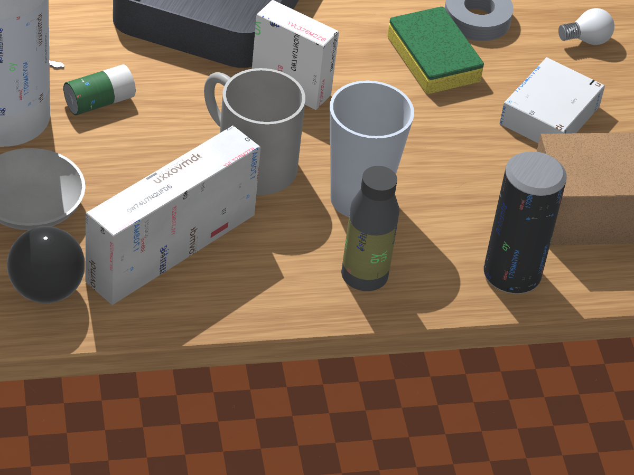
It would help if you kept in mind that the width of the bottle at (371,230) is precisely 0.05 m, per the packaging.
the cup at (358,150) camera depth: 2.04 m
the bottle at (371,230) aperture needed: 0.05 m
